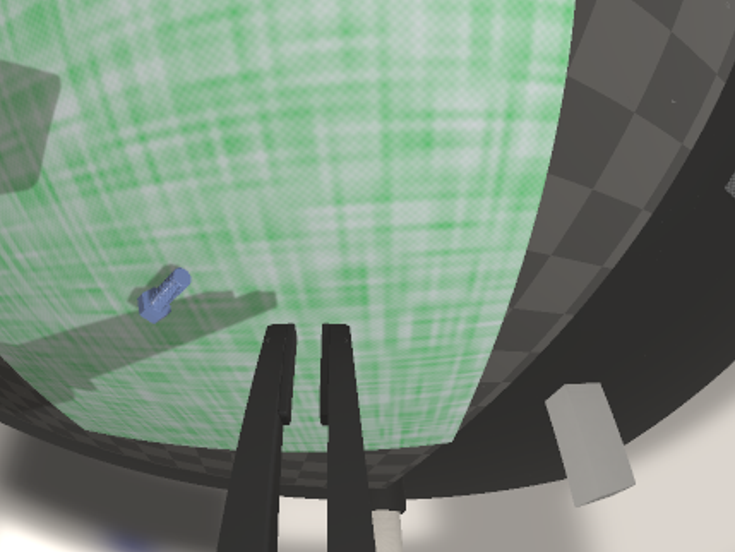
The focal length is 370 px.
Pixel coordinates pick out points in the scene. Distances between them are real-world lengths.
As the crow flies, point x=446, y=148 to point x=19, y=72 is 5.4 inches.
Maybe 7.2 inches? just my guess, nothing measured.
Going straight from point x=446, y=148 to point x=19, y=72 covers 5.4 inches.
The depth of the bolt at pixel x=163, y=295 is 4.9 inches.
